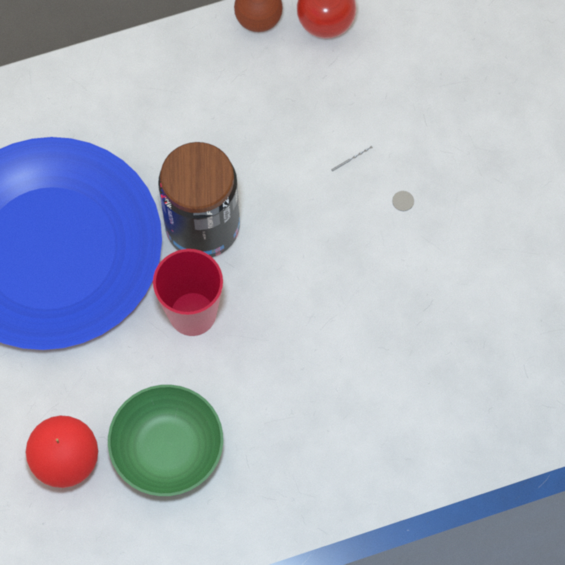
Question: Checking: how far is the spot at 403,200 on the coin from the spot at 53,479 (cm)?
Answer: 51

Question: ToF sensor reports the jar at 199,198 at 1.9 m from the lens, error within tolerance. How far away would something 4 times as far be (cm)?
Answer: 760

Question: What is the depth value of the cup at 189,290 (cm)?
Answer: 200

